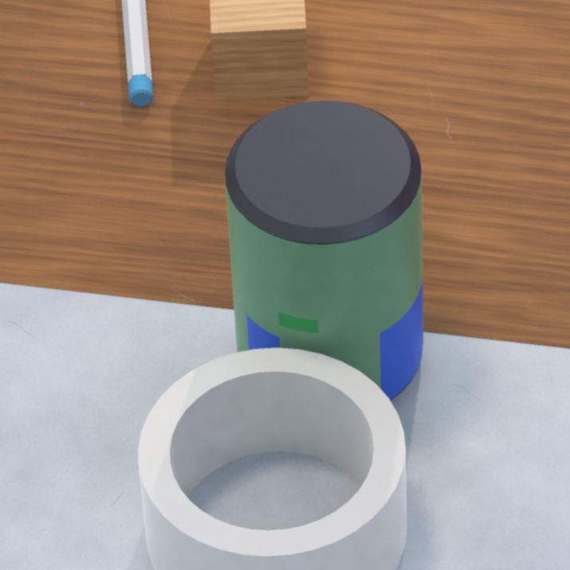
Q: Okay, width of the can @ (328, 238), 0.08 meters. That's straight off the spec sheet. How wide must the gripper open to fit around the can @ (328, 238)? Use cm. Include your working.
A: True size ≈ 8.0 cm, as given
So the width is 8.0 cm.
